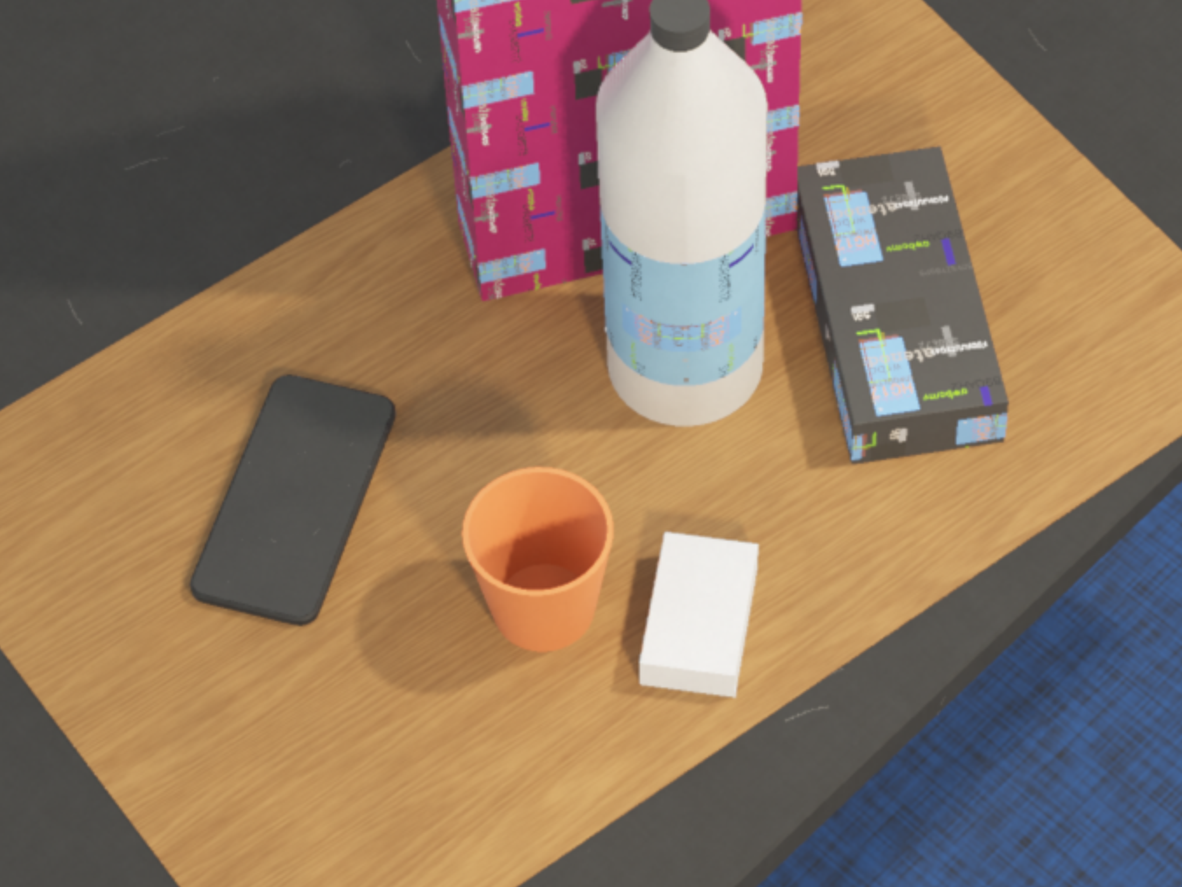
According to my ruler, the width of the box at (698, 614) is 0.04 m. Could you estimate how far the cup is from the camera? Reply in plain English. 1.58 m from the camera.
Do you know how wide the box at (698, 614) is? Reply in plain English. I'll go with the given 0.04 m.
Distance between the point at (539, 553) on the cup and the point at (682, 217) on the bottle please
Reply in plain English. I get 0.17 m.
